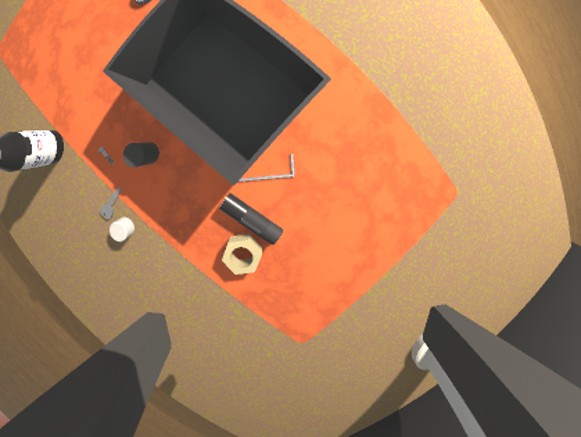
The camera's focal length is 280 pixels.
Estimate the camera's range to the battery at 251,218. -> 28.1cm
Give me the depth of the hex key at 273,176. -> 28.9cm
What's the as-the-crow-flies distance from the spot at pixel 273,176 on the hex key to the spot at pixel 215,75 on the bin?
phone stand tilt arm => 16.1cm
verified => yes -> 12.5cm
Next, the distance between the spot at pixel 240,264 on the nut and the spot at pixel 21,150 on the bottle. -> 28.1cm
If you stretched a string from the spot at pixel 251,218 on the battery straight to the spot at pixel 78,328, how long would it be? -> 147.4cm
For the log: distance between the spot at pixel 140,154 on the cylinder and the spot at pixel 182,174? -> 5.6cm
